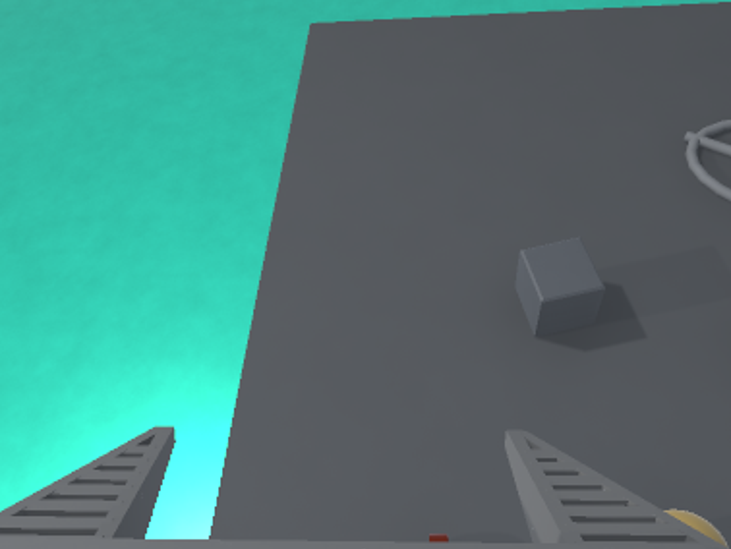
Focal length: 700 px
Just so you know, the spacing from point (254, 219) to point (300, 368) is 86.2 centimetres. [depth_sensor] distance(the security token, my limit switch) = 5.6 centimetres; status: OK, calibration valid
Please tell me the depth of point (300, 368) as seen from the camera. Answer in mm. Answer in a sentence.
The camera is 331 mm from point (300, 368).

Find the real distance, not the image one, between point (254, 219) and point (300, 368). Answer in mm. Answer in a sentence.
It comes to 862 mm.

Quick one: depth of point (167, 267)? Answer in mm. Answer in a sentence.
The depth is 1128 mm.

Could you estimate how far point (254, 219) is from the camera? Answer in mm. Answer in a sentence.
The depth is 1168 mm.

